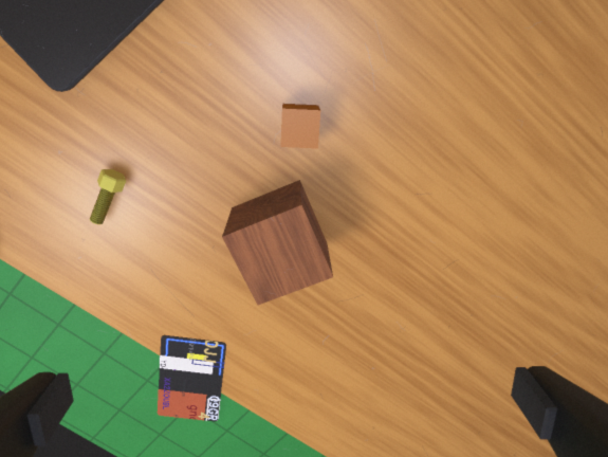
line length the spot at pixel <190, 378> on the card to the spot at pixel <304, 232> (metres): 0.191
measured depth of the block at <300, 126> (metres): 0.296
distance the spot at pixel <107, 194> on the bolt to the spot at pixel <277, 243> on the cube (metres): 0.128
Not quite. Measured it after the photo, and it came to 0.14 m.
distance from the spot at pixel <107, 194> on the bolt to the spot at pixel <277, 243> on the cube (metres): 0.14
